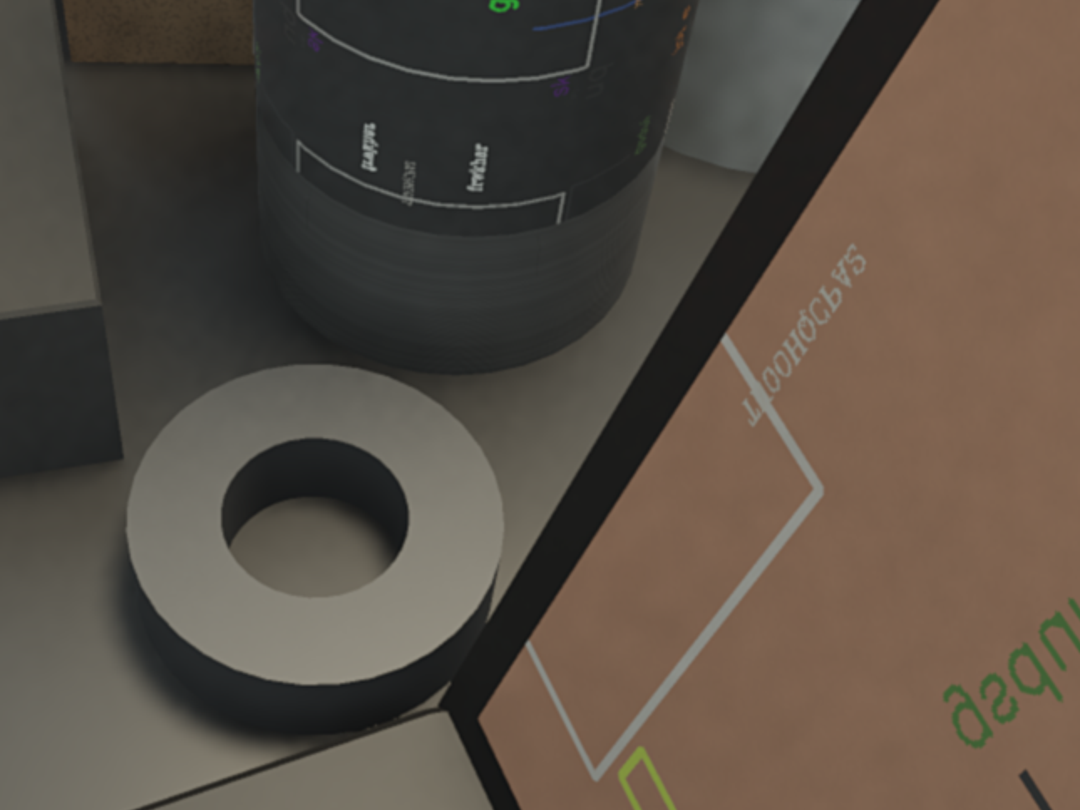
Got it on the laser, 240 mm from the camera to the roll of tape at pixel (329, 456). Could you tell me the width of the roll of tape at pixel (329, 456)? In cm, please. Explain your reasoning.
Depth ≈ 24.0 cm (as stated)
Edge pixels: (129, 549), (499, 549)
Apparent size = 499 − 129 = 370 px
Focal length ≈ 1800 px
True size = depth × apparent size / focal length = 24.0 × 370 / 1800 = 4.9 cm
